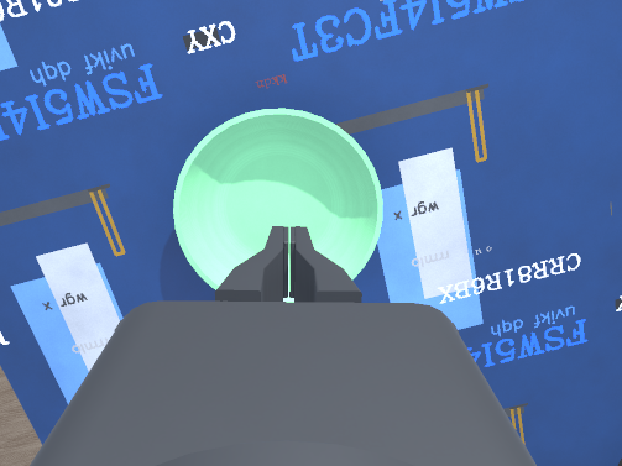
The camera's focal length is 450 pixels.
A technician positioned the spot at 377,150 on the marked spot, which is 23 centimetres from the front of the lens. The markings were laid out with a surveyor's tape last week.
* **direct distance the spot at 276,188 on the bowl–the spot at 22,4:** 14.1 centimetres
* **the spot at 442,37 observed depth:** 21.5 centimetres
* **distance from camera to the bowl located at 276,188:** 22.9 centimetres
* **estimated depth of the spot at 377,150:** 23 centimetres
